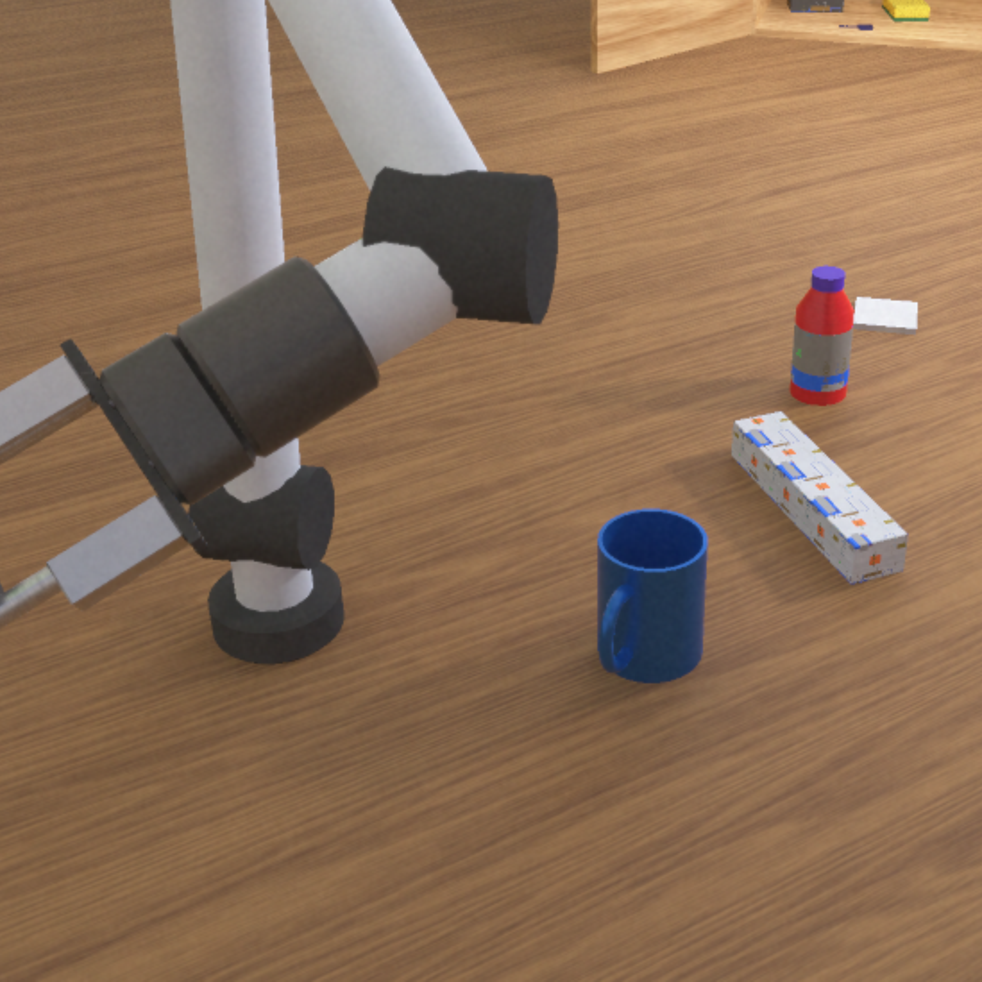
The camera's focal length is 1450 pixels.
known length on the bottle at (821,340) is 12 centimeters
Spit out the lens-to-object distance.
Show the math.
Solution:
Actual size ≈ 12.0 cm, as given
Opposite edges: (816, 405), (829, 268)
Size in pixels = √((829 - 816)² + (405 - 268)²) = 138 px
Depth = focal length · actual size / size in pixels = 1450 · 12.0 / 138 = 126.1 cm
